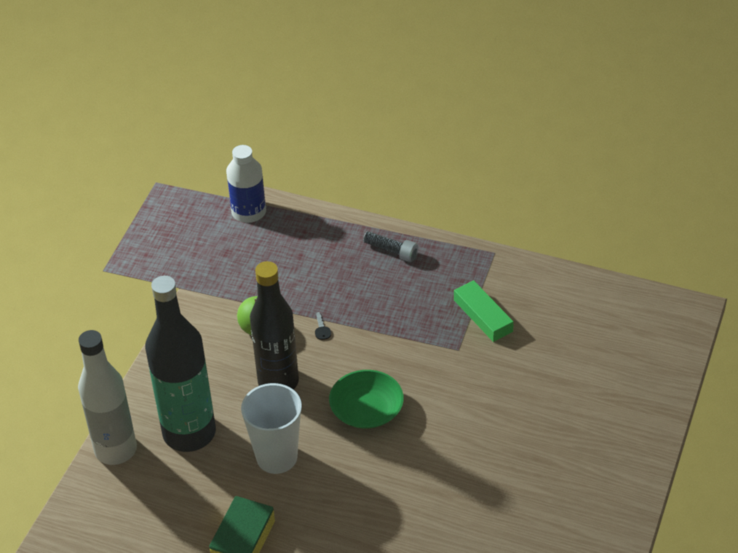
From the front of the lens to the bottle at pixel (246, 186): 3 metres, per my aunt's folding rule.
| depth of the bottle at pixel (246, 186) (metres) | 3 |
